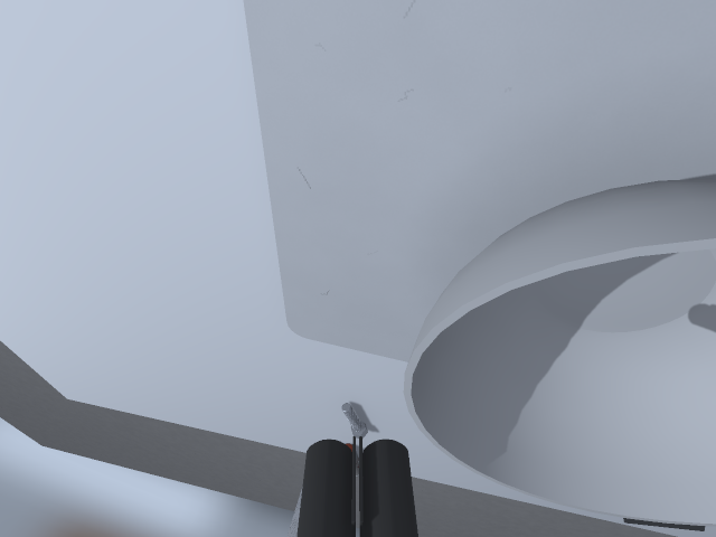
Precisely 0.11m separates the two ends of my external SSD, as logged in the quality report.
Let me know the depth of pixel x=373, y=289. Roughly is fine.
Somewhere near 0.24m.
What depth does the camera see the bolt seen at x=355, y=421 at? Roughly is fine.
Close to 0.36m.
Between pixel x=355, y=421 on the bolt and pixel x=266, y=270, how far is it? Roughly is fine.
Around 0.17m, point to point.
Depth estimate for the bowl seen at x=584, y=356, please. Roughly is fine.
I'd estimate 0.22m.
